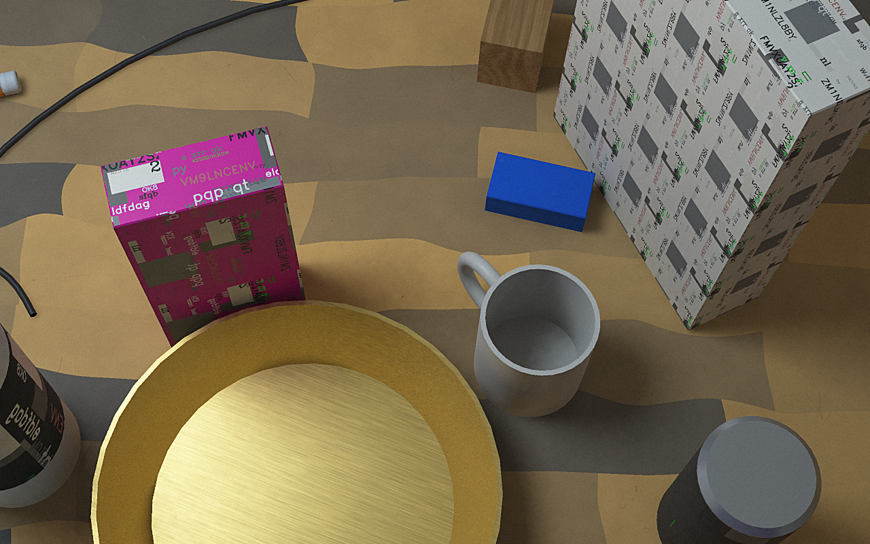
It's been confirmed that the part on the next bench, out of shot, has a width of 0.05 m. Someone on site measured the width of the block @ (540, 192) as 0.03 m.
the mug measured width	0.05 m
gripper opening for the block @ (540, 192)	0.03 m
